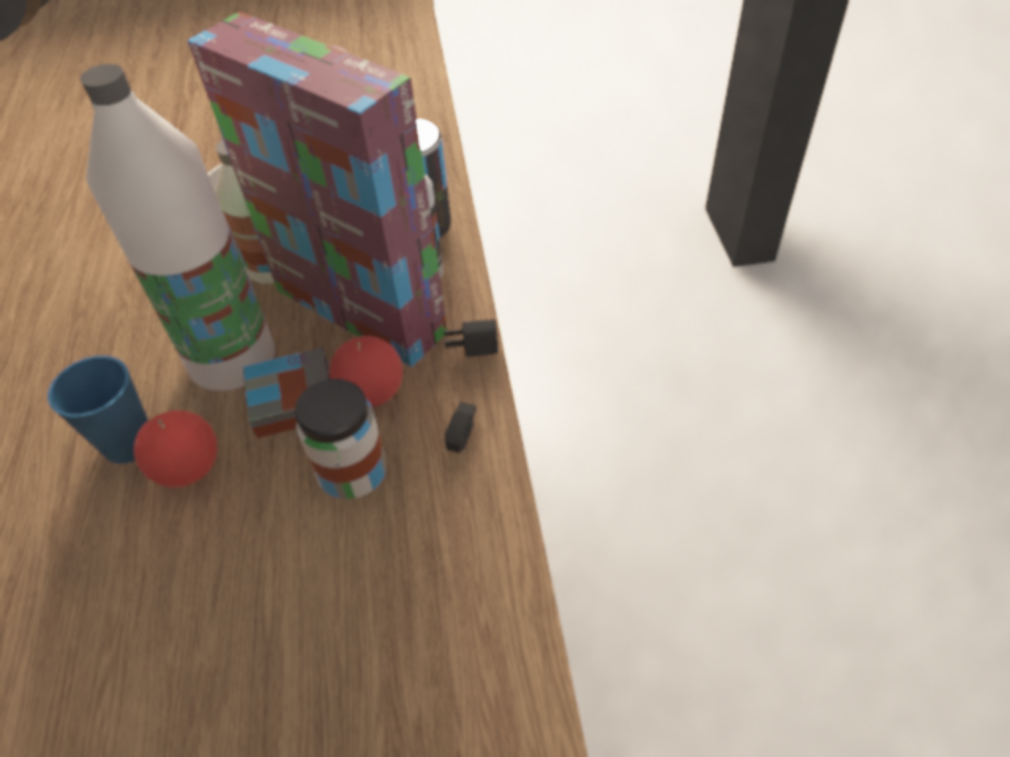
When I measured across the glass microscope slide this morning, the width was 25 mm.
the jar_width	59 mm
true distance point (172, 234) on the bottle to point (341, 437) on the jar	212 mm
